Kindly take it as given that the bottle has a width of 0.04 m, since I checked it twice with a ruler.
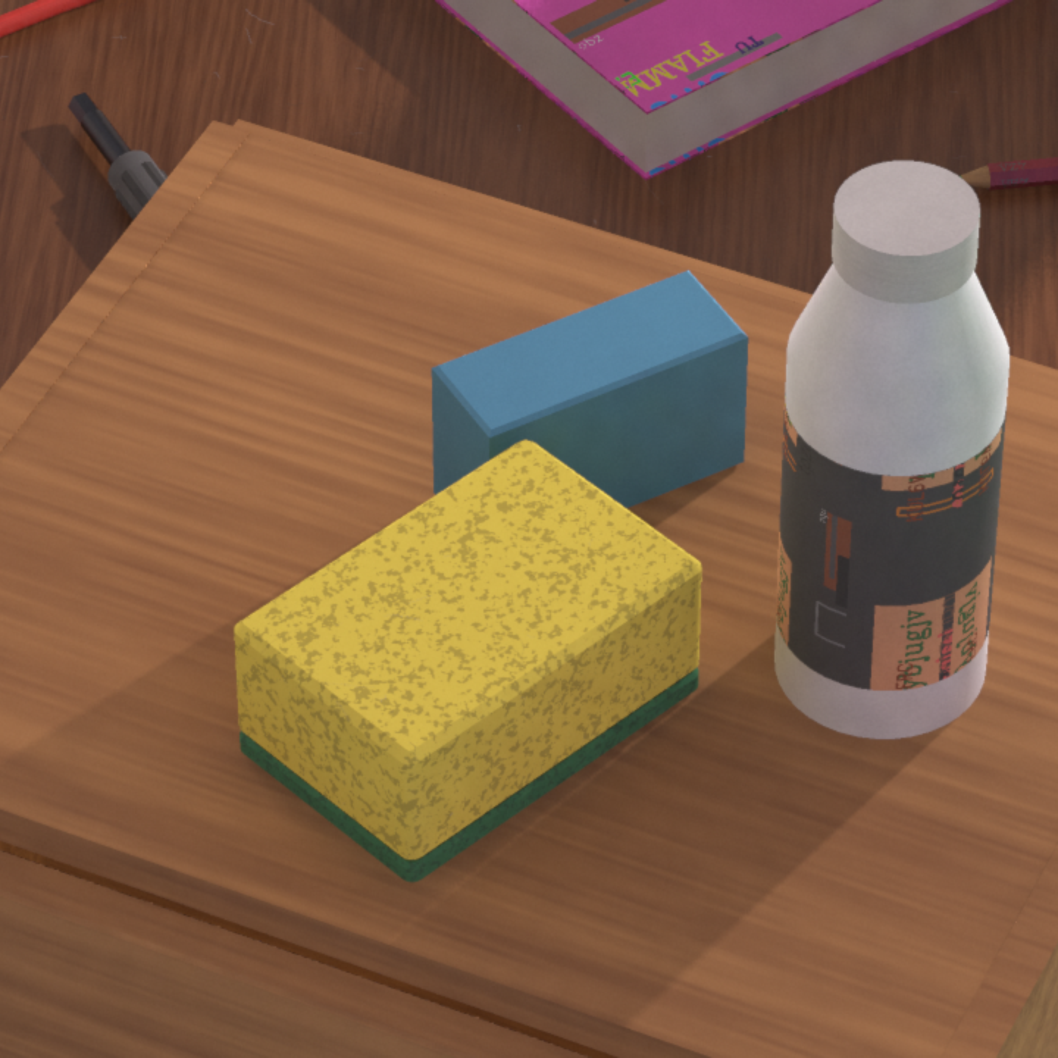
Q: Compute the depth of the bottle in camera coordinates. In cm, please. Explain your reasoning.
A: True size = 4.0 cm (your figure)
Edges: (784, 444), (1002, 455)
Size in pixels = sqrt((1002 - 784)**2 + (455 - 444)**2) = 218 px
Focal length ~ 5780 px
Distance = focal length * true size / size in pixels = 5780 * 4.0 / 218 = 106.1 cm
